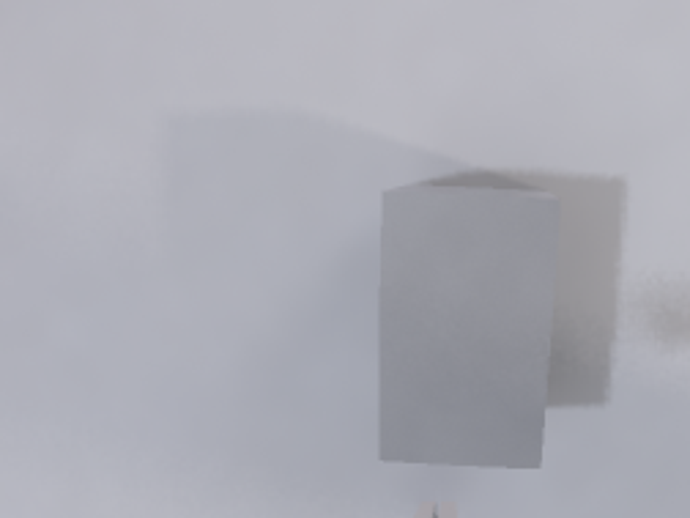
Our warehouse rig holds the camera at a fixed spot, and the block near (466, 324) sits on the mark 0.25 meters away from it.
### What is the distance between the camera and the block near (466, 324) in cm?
25 cm

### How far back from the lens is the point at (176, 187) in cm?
34.4 cm

